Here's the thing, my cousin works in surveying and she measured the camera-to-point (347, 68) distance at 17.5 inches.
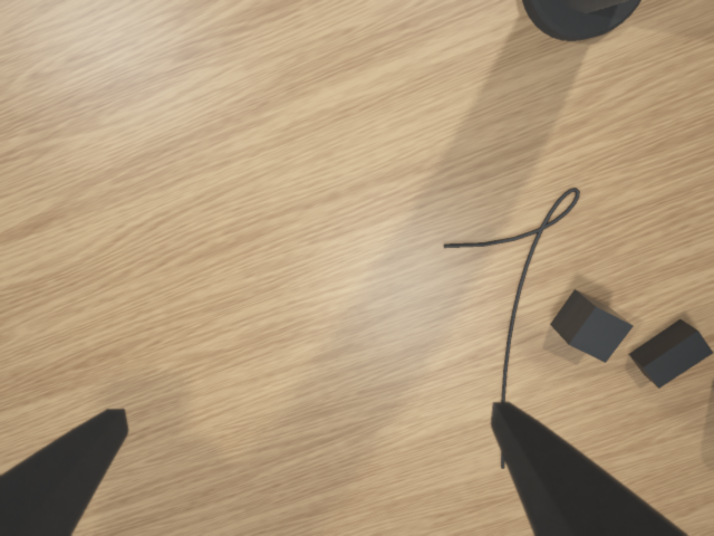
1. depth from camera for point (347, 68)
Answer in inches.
17.5 inches
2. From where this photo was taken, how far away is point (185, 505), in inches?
about 23.7 inches
